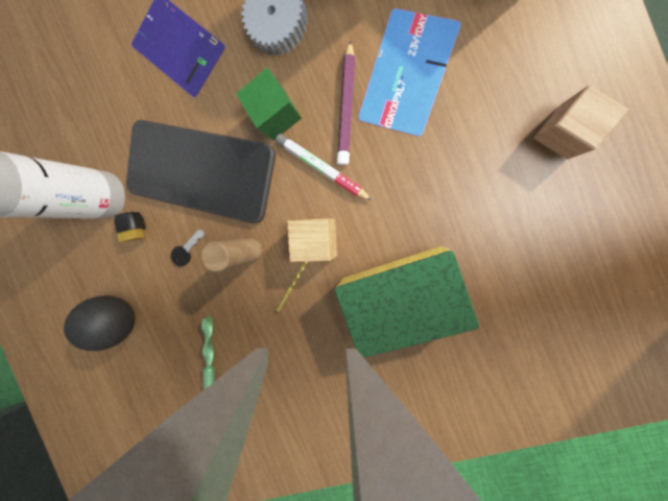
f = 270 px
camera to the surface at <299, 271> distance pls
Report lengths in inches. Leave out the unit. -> 9.6
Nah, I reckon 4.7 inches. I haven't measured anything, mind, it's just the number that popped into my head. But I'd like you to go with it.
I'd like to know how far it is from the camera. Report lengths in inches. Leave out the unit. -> 9.6
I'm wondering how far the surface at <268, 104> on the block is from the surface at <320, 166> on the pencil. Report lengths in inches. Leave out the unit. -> 2.4
